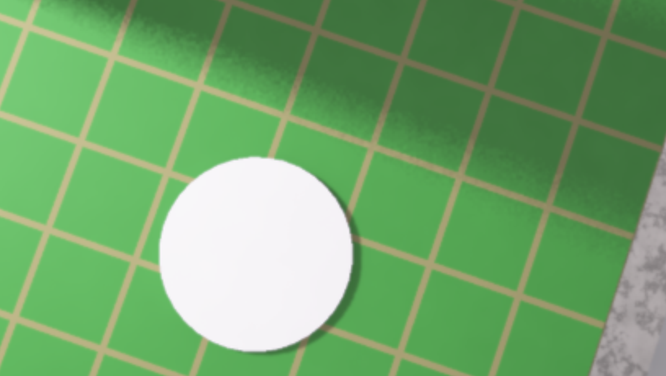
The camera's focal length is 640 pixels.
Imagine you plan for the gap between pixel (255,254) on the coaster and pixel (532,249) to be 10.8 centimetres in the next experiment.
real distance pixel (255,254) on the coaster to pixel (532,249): 14.7 centimetres
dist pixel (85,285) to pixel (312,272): 12.1 centimetres
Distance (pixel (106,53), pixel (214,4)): 6.4 centimetres
